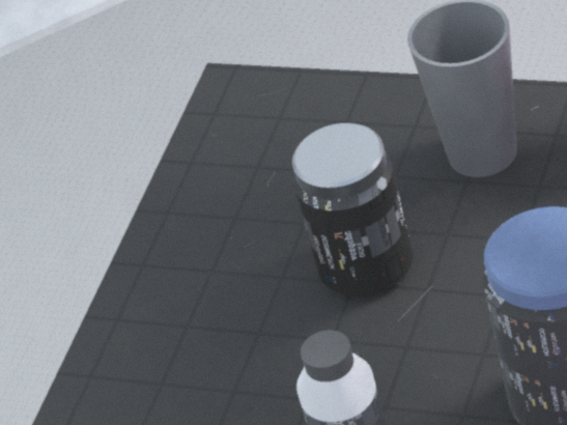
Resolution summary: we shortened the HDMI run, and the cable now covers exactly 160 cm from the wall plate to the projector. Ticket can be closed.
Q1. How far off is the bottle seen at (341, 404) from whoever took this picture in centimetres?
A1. 143 cm

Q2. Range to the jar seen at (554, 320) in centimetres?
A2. 138 cm

